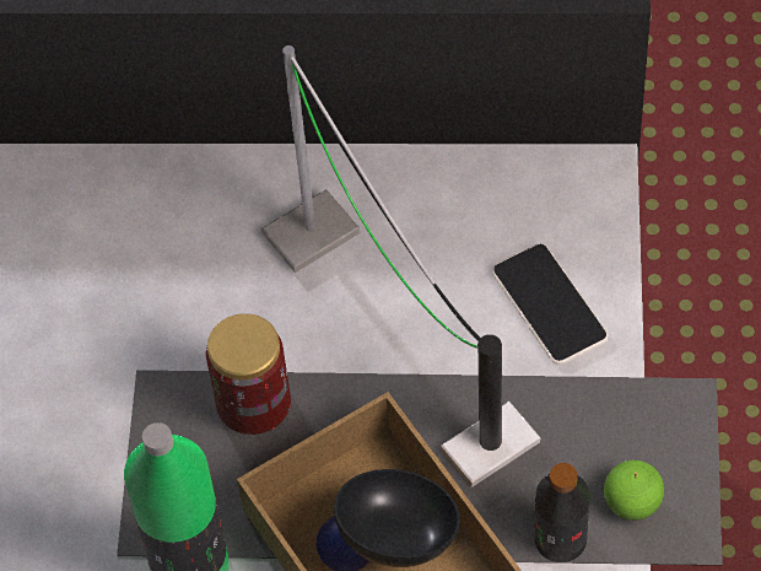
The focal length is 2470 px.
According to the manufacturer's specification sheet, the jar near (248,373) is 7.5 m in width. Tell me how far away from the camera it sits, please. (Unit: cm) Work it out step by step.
7.5 m can't be right, so I'll go by the picture.
Actual size: about 8.4 cm
Edges: (211, 380), (285, 367)
Size in pixels = sqrt((285 - 211)^2 + (380 - 367)^2) = 75 px
Depth = focal length * actual size / size in pixels = 2470 * 8.4 / 75 = 276.6 cm
